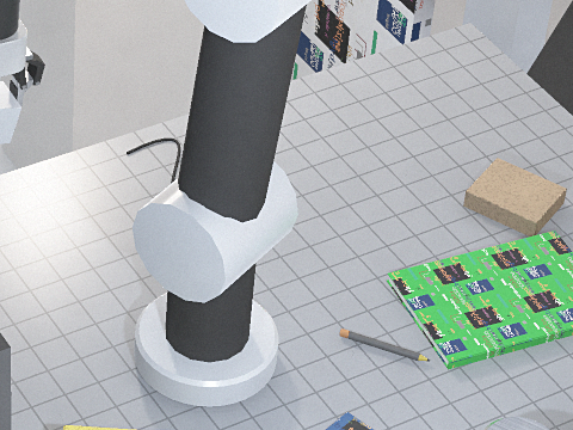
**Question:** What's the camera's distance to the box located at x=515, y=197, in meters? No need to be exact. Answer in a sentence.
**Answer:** The z-distance from the camera to the box located at x=515, y=197 is 2.4 m.

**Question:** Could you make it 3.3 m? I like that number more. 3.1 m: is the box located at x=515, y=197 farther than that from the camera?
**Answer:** Nope.

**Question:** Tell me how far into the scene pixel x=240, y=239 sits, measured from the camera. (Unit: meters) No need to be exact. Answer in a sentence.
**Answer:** Pixel x=240, y=239 has a depth from the camera of 2 m.

